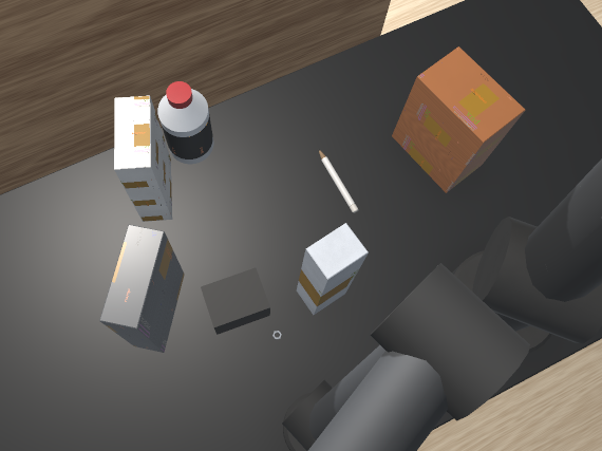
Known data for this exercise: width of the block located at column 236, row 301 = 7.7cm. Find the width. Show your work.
Physical size ≈ 7.7 cm (from the question)
So the width is 7.7 cm.
